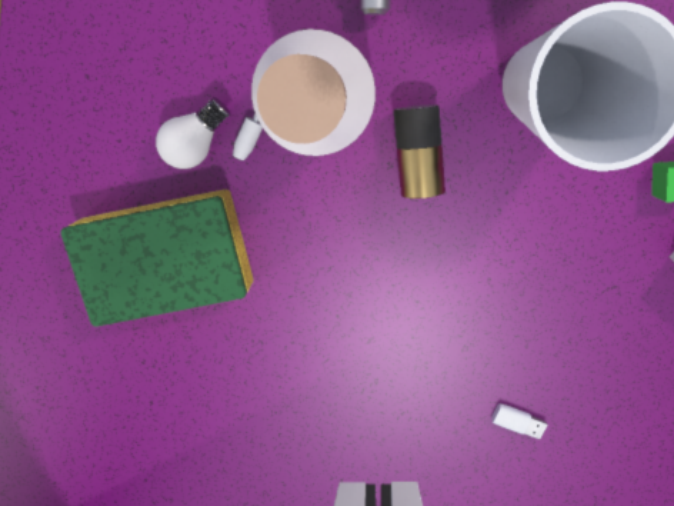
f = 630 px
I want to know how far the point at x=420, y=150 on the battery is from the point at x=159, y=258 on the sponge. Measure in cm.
16.1 centimeters
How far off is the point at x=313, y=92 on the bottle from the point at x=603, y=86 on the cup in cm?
19.1 centimeters
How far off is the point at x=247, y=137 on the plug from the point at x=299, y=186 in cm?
4.2 centimeters
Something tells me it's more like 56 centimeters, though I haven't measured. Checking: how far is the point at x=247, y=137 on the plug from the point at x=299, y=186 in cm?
4.2 centimeters
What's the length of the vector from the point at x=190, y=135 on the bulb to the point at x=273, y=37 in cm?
7.3 centimeters
